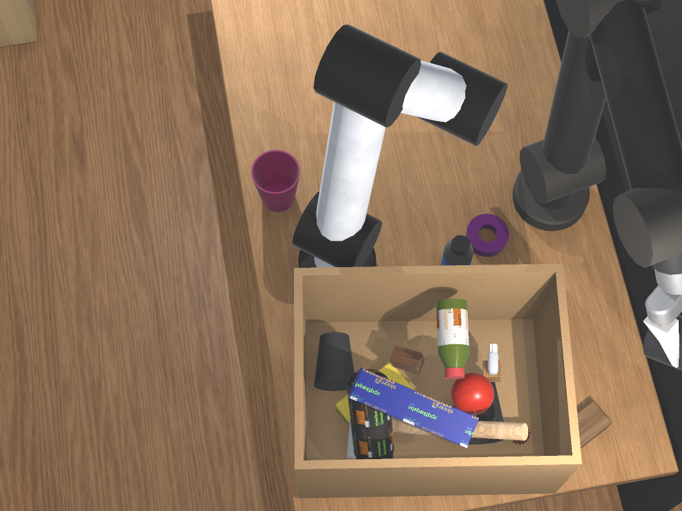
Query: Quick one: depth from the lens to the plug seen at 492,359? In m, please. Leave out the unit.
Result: 1.81
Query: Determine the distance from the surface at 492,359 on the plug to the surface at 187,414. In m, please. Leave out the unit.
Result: 0.95
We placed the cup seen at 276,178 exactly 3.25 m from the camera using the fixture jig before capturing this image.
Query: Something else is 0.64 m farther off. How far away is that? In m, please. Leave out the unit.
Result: 3.89
